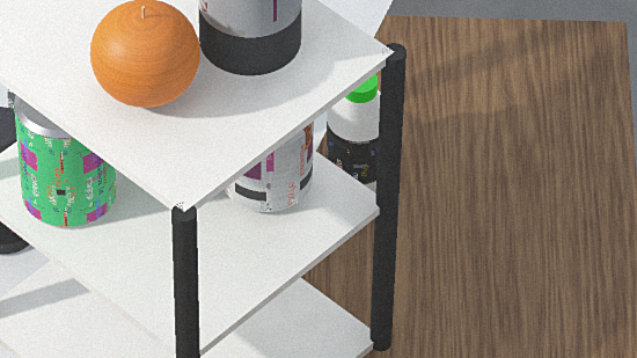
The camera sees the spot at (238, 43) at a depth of 2.2 metres.
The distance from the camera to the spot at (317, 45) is 2.2 metres.
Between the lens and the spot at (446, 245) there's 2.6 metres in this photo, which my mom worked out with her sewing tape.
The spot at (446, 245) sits 2.6 metres from the camera.
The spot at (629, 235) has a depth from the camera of 2.6 metres.
